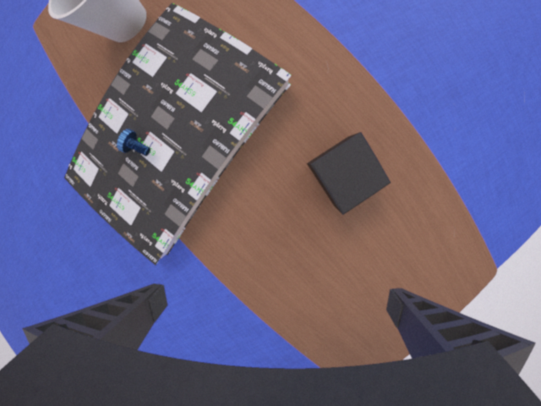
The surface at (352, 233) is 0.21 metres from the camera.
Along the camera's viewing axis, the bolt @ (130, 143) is 0.172 metres out.
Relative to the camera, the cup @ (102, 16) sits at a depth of 0.14 metres.
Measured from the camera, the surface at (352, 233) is 0.21 metres away.
